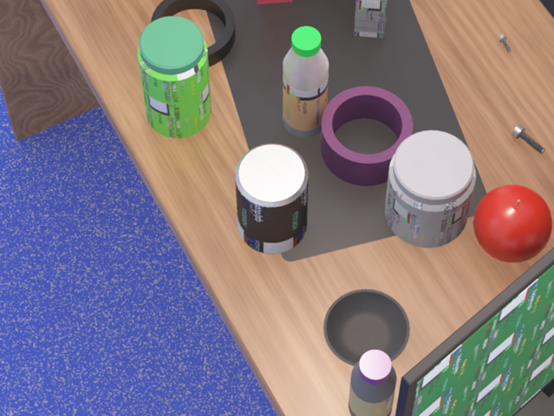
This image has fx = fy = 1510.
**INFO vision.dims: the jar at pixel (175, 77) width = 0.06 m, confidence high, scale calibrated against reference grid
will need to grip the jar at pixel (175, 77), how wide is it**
0.06 m

